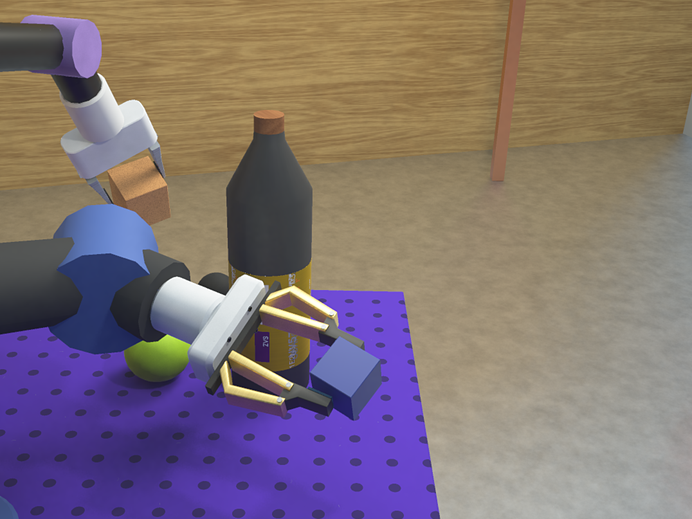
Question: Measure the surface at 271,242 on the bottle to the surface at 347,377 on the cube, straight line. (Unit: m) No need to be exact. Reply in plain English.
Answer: Somewhere around 0.2 m.

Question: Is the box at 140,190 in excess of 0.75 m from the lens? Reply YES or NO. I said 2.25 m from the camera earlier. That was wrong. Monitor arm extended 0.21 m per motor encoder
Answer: YES

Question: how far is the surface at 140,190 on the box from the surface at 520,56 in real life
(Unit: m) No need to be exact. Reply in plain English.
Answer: Approximately 3.06 m.

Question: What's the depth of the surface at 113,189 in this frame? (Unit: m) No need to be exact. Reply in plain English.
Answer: Its depth is about 1.21 m.

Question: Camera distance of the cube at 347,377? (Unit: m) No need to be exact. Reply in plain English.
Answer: The cube at 347,377 sits about 0.67 m away.

